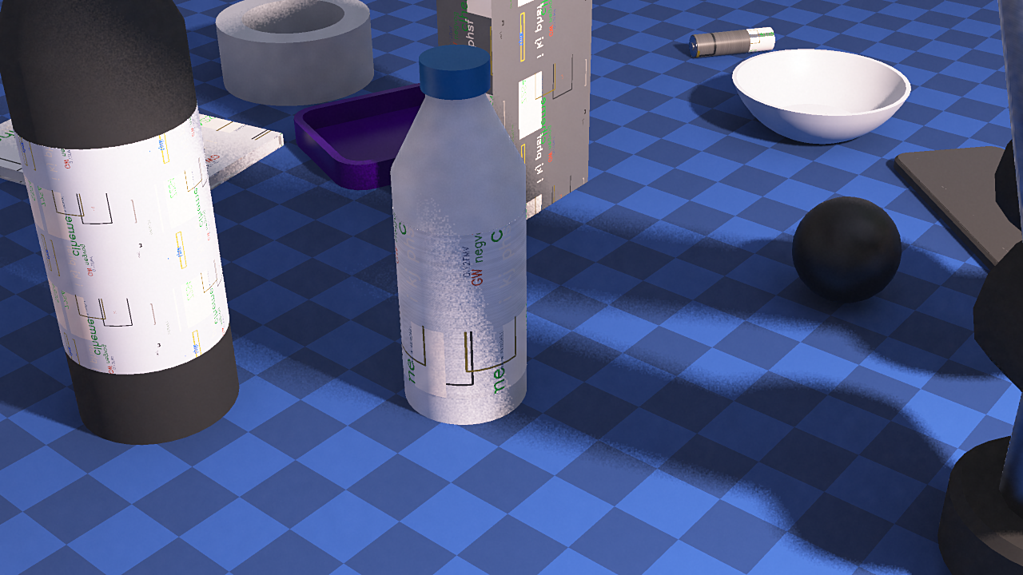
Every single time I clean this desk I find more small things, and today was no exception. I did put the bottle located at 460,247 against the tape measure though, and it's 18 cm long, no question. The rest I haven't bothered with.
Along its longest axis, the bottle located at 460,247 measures 18 cm.
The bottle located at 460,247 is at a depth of 56 cm.
